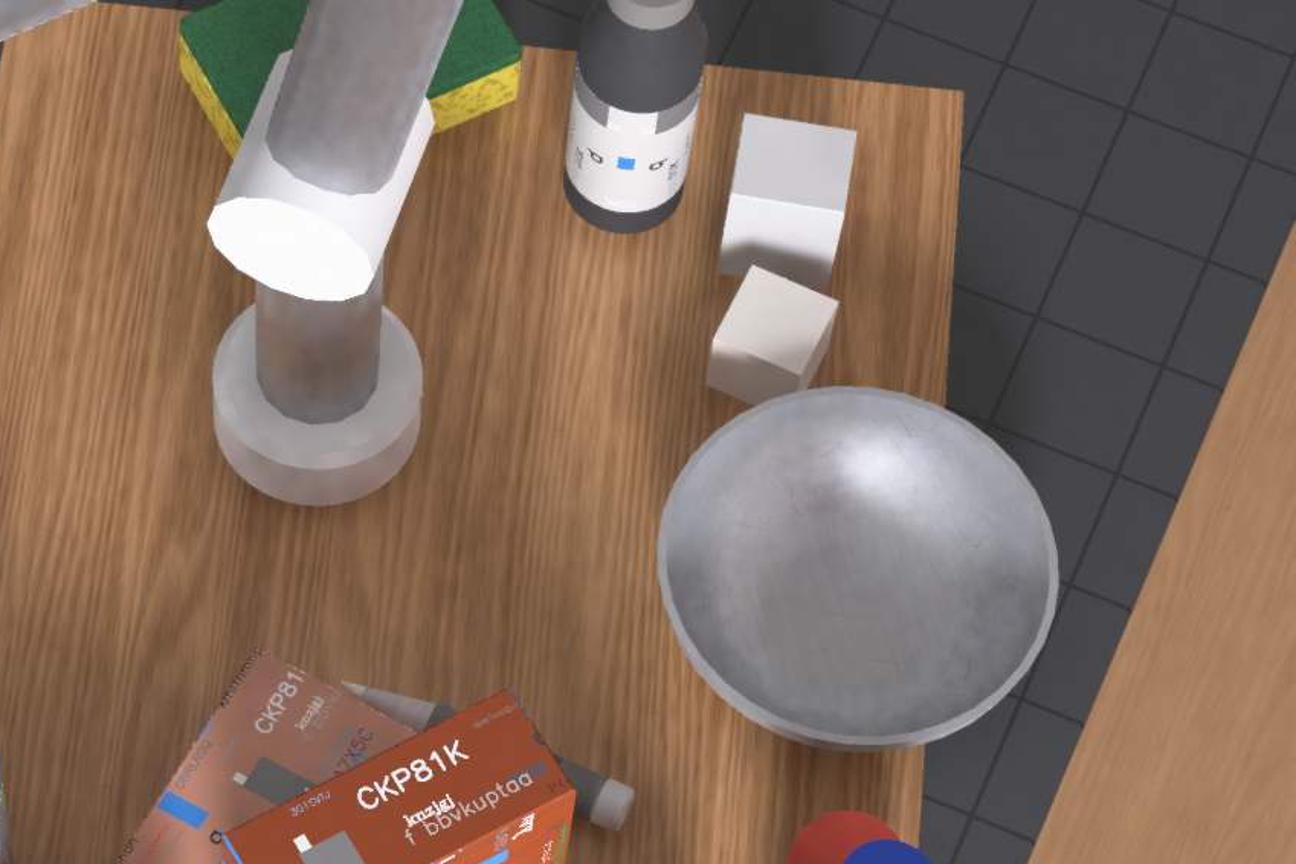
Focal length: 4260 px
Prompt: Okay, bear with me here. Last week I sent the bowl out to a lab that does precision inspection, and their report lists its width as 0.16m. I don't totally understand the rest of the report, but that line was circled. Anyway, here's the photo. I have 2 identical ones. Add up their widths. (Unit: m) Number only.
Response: 0.32

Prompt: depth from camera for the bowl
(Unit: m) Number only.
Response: 1.76

